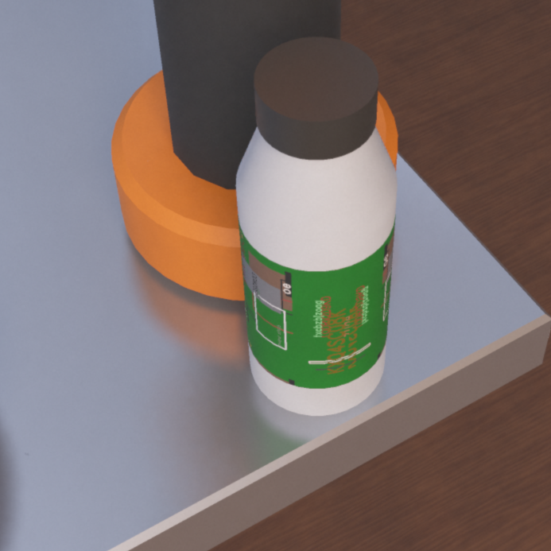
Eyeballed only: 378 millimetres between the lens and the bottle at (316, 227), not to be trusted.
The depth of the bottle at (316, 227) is 303 millimetres.
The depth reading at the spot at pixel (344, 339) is 341 millimetres.
